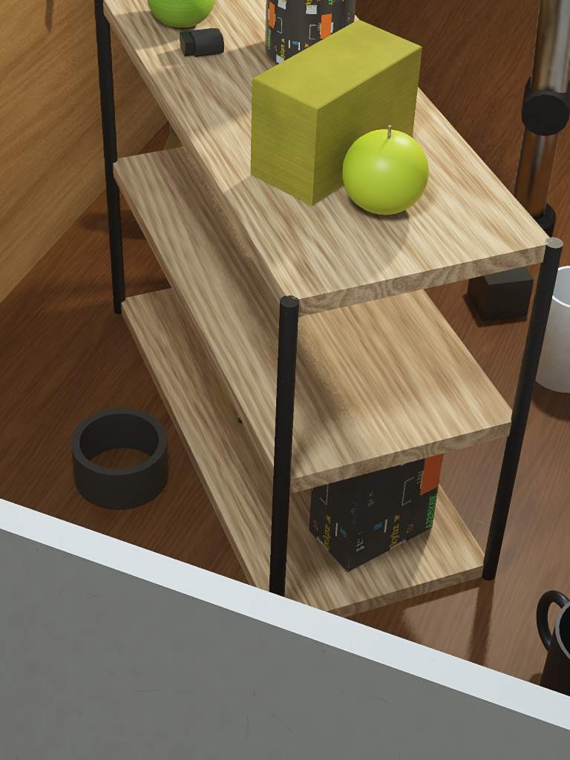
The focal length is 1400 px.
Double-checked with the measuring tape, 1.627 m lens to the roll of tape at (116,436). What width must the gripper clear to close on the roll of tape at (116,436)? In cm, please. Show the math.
Distance from the camera = 162.7 cm (your figure)
Opposite edges: (73, 460), (167, 457)
Size in the image = √((167 − 73)² + (460 − 457)²) = 94 px
Real size = distance from the camera × size in the image ÷ focal length = 162.7 × 94 ÷ 1400 = 10.9 cm
